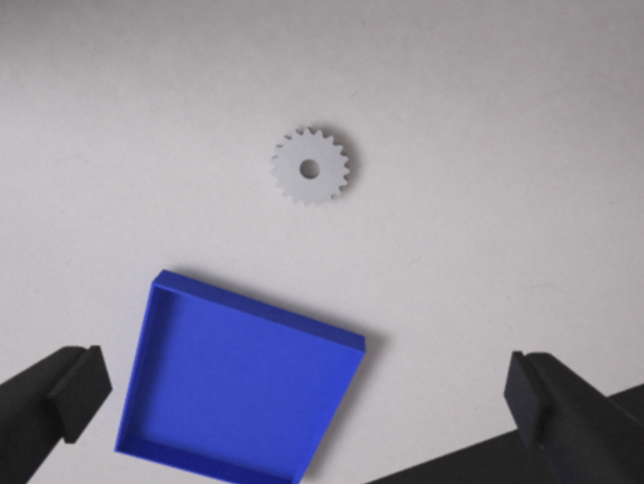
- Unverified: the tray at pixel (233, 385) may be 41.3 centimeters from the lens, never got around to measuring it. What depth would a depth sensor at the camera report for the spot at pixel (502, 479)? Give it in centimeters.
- 140.5 centimeters.
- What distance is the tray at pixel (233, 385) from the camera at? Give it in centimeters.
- 37.9 centimeters.
